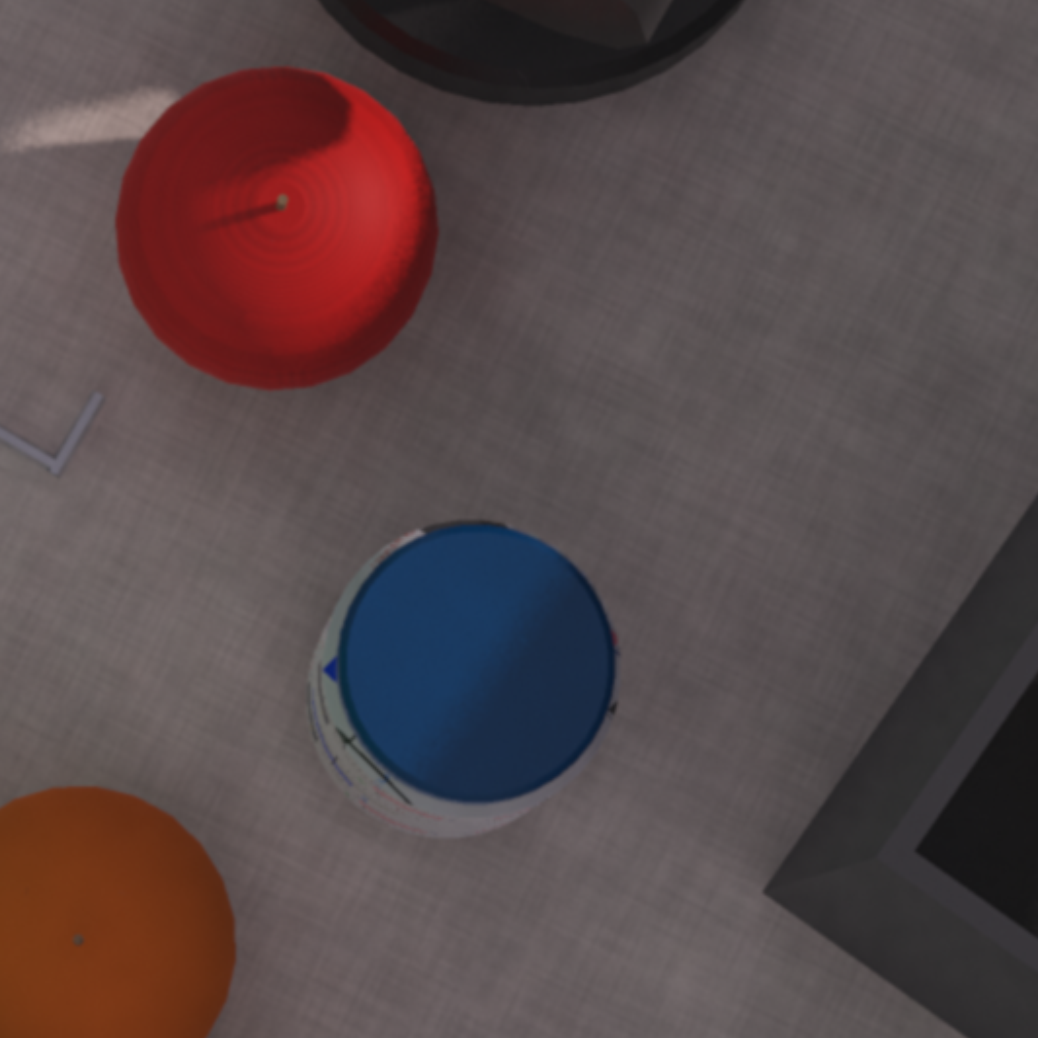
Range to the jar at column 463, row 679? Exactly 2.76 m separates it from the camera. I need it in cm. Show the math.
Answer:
Distance = 276.0 cm, as given
So the depth is 276.0 cm.
